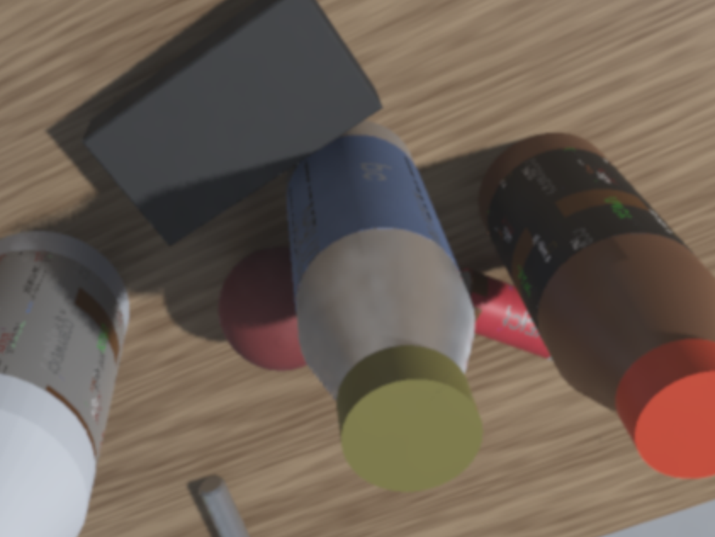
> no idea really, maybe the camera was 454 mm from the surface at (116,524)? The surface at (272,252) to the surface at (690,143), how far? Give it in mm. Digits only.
145
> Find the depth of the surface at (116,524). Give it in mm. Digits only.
391
